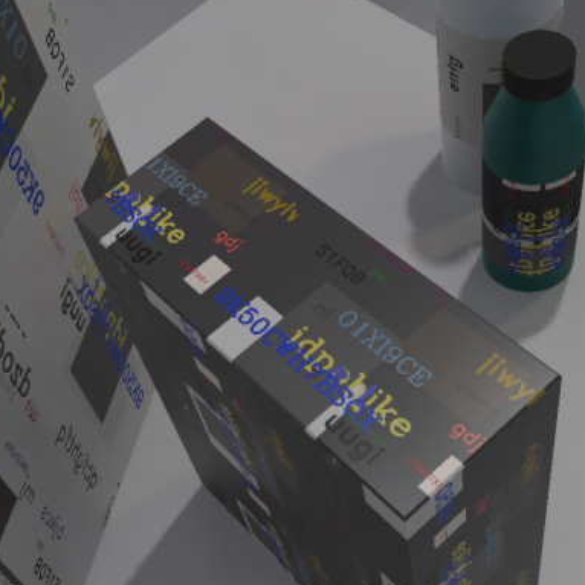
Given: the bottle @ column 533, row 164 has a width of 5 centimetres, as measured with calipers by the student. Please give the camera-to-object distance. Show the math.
True size ≈ 5.0 cm (as stated)
Edge pixels: (483, 161), (584, 161)
Size in pixels = 584 − 483 = 101 px
Focal length ≈ 1070 px
Depth = focal length × true size ÷ size in pixels = 1070 × 5.0 ÷ 101 = 53.0 cm
